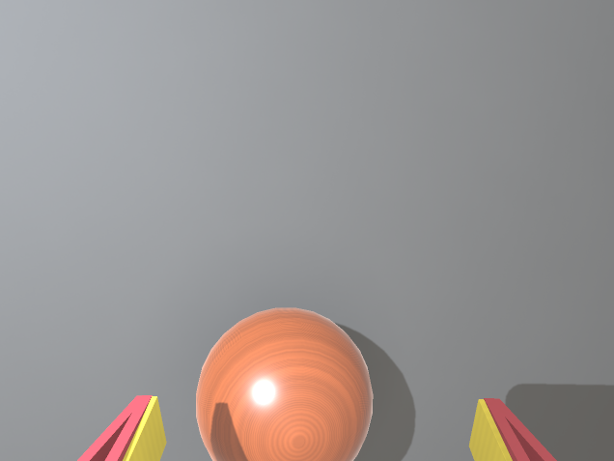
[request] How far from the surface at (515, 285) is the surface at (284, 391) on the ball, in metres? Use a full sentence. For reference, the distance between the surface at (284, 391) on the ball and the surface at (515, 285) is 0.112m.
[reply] The segment joining the surface at (284, 391) on the ball and the surface at (515, 285) has a length of 0.112m.
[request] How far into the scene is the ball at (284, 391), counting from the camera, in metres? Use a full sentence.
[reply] The camera is separated from the ball at (284, 391) by 0.105m.
